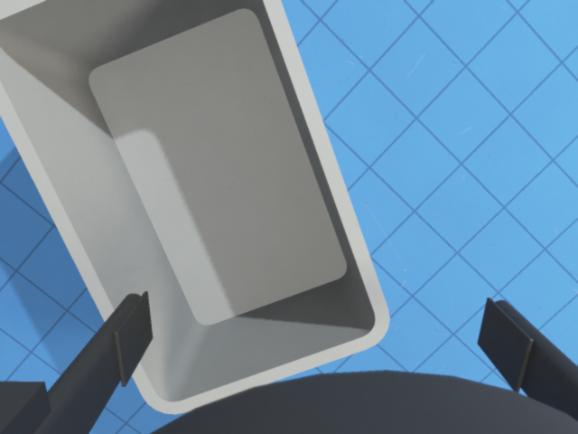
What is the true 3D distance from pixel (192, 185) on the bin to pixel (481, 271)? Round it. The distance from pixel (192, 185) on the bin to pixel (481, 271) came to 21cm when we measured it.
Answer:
21cm.
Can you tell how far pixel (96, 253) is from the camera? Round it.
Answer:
Roughly 17cm.
